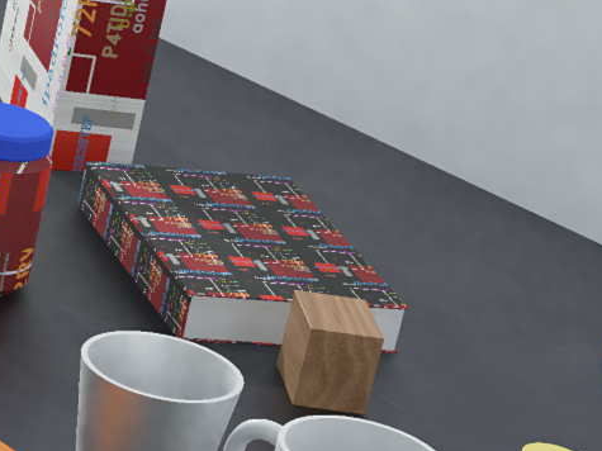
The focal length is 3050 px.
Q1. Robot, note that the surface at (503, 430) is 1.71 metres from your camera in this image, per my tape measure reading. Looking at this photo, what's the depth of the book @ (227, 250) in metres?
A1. 1.8

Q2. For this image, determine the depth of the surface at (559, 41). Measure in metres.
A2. 2.05

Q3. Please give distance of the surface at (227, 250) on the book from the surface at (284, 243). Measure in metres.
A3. 0.05

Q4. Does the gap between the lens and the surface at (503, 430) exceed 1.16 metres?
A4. Yes

